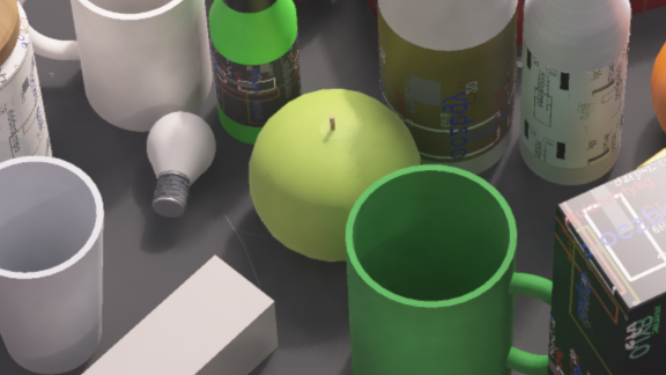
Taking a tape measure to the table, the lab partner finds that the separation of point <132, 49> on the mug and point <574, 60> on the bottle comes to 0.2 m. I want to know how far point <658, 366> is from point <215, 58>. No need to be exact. 0.3 m
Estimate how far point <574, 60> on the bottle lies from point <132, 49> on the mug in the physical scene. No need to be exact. 0.2 m
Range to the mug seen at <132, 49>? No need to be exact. 1.4 m
